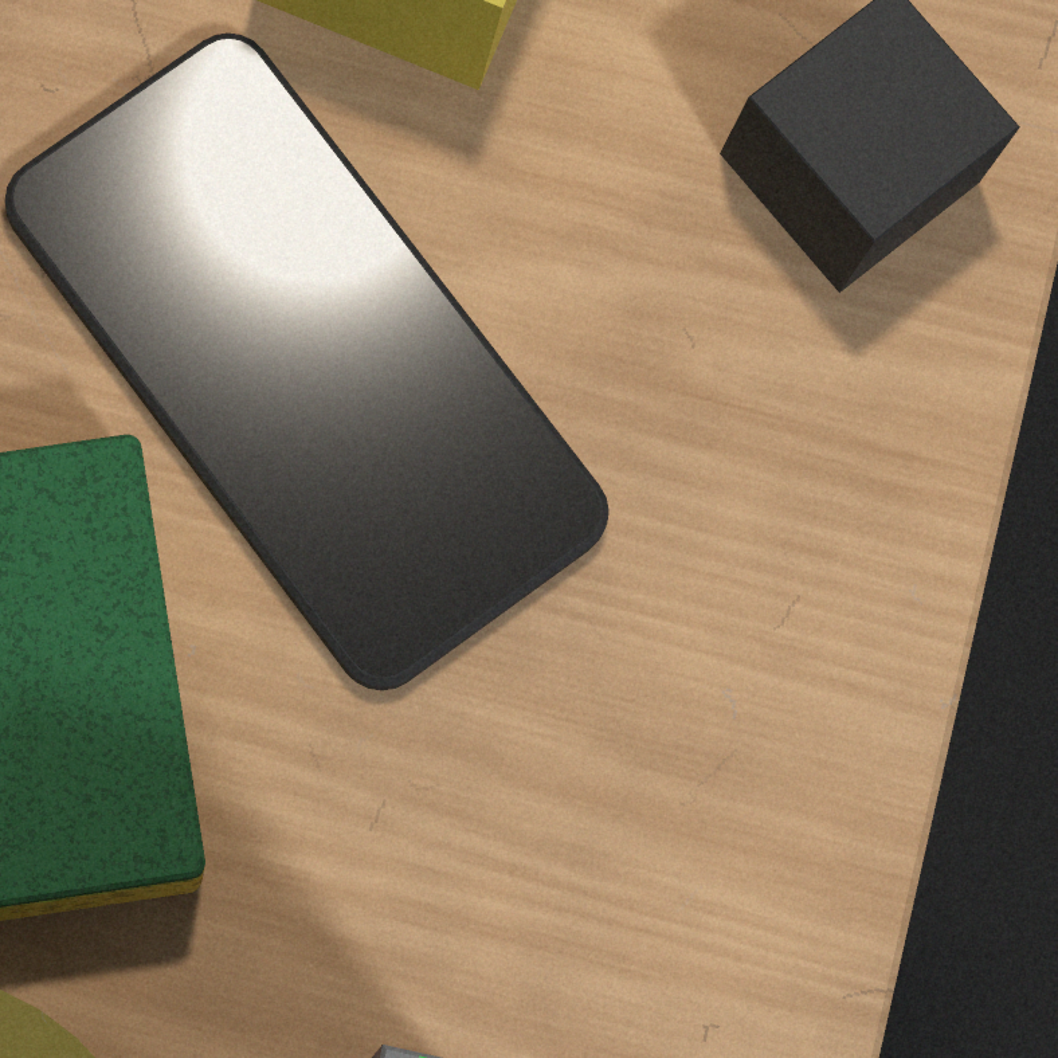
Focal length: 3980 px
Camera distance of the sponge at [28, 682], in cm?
It's about 85.7 cm away.
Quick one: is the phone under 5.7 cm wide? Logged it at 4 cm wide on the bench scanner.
Yes
